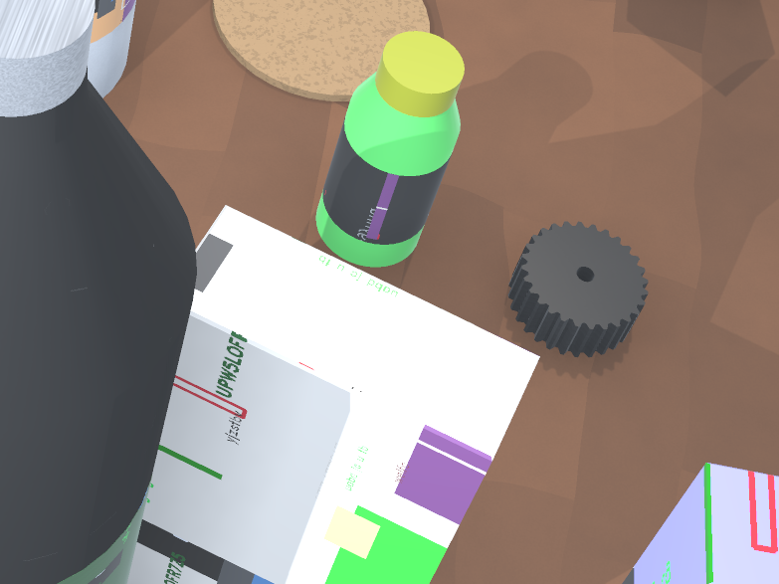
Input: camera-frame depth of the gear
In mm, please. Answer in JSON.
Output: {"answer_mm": 695}
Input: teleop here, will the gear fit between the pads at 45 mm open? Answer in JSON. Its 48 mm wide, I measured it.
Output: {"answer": false}
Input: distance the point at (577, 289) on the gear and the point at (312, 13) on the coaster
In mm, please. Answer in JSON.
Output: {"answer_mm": 166}
